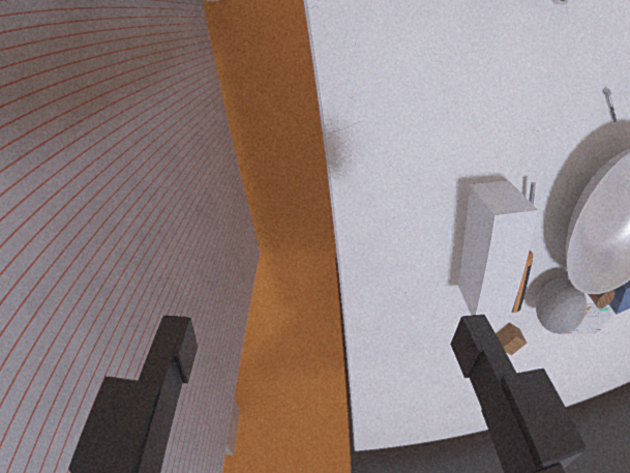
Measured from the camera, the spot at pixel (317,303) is 47.3in away.
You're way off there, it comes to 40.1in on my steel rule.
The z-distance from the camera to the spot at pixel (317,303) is 40.1in.
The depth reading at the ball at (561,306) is 9.1in.
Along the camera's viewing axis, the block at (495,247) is 7.6in out.
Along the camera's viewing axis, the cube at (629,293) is 9.1in out.
